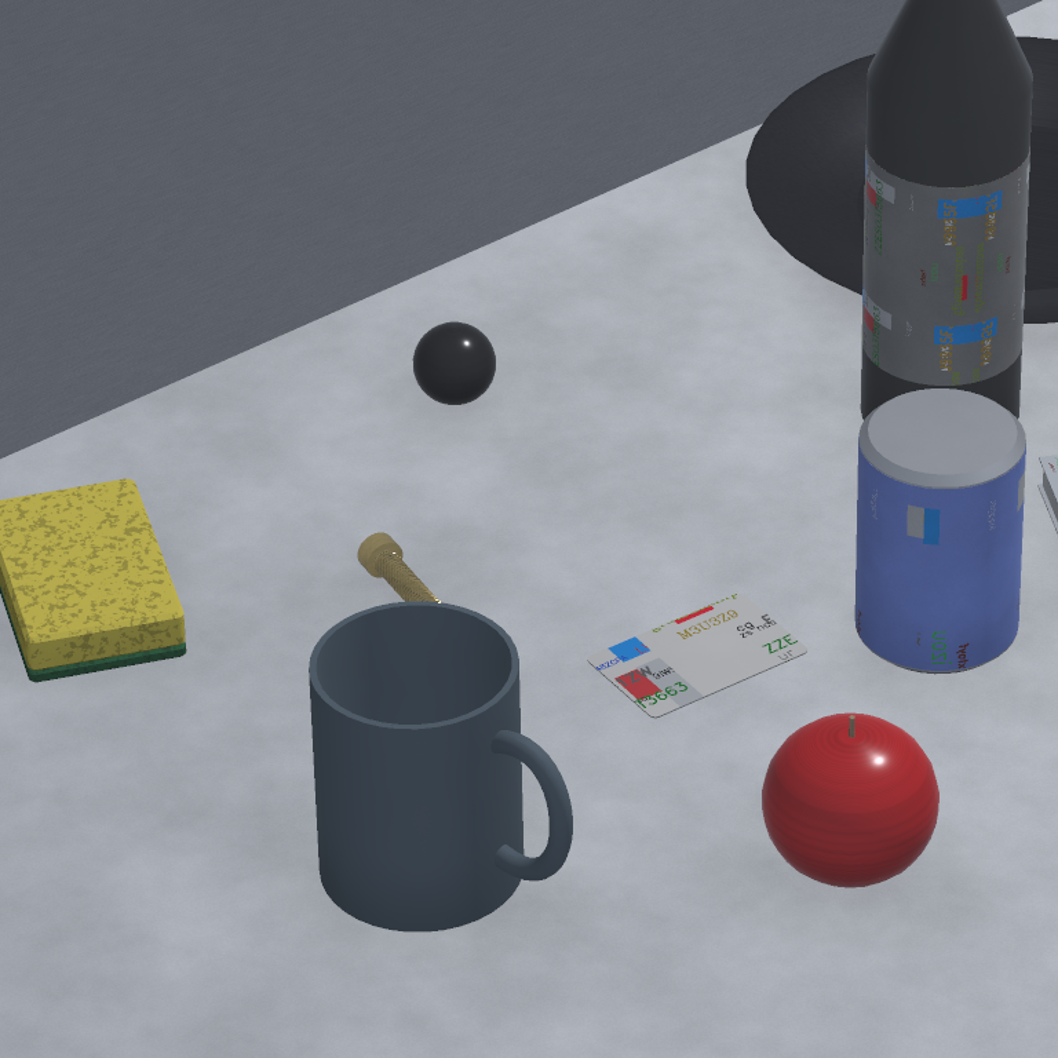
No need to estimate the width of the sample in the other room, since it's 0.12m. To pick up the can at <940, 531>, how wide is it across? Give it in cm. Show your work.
Depth: about 250.4 cm
Opposite edges: (857, 528), (1021, 533)
Apparent size = sqrt((1021 - 857)^2 + (533 - 528)^2) = 164 px
Focal length: about 5650 px
Physical size = depth * apparent size / focal length = 250.4 * 164 / 5650 = 7.3 cm
